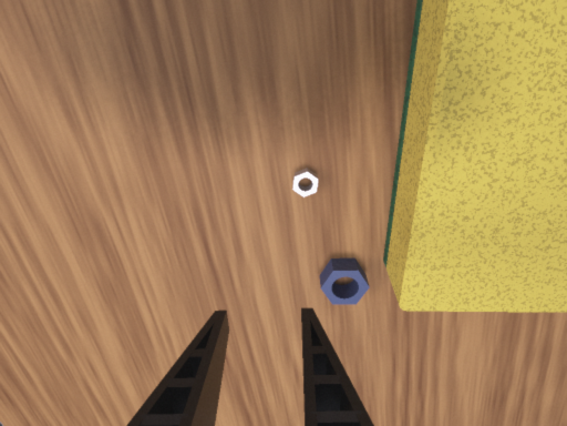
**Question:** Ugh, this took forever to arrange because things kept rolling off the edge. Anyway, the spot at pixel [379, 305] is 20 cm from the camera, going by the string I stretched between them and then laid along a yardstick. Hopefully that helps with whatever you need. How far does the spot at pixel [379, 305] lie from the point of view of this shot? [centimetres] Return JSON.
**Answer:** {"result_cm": 20}

